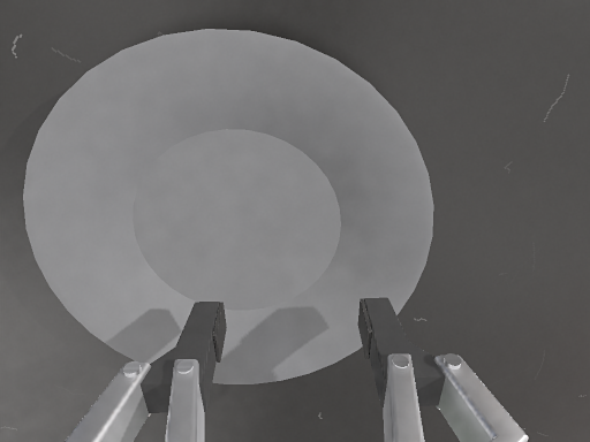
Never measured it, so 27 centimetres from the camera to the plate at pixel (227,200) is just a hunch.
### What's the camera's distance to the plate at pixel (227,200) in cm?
14.9 centimetres.

